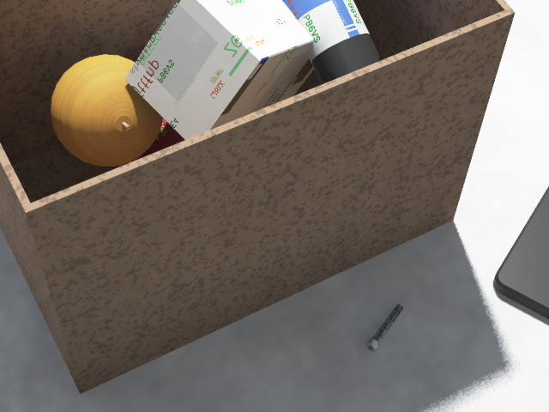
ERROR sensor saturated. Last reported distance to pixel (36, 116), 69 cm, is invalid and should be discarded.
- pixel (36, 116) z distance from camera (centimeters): 79.4
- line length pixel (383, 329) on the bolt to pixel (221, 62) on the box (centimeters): 22.4
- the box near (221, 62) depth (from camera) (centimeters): 65.1
